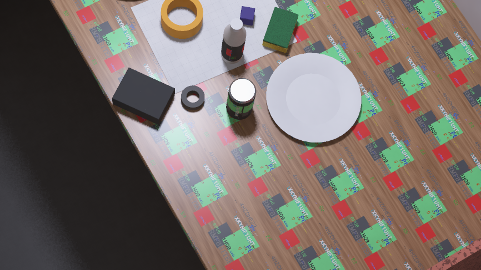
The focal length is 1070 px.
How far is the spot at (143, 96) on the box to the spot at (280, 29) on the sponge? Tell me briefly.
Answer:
Somewhere around 0.39m.
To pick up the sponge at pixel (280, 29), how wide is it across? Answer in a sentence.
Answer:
I'd put it at 0.06m.
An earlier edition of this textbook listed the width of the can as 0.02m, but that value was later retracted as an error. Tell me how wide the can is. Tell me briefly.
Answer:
Around 0.06m, I'd say.
